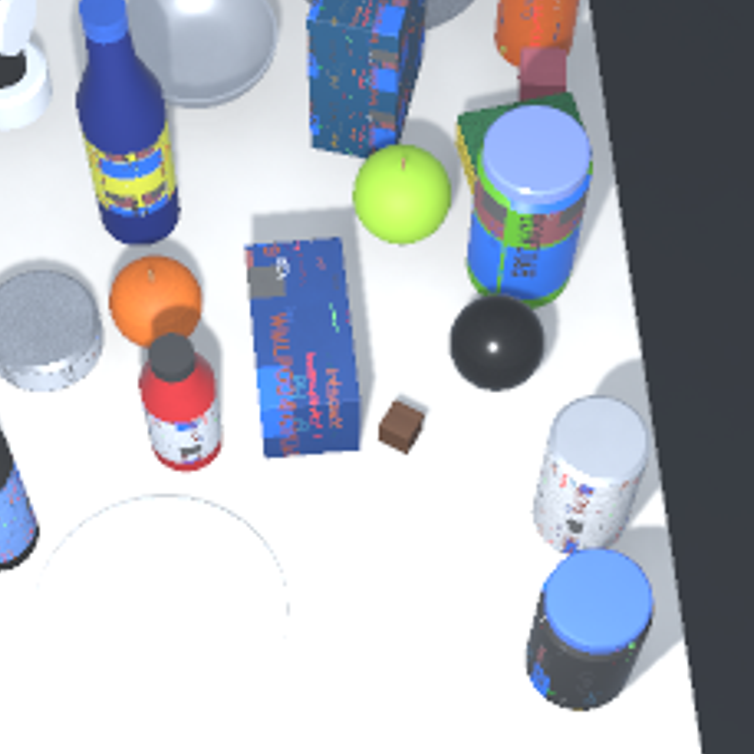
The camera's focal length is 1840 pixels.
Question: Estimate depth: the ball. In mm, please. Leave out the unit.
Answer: 1272

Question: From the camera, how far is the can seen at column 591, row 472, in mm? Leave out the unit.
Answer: 1171

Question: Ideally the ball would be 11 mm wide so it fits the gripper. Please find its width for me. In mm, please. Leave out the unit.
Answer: 64

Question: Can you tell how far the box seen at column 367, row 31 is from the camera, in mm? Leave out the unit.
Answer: 1266

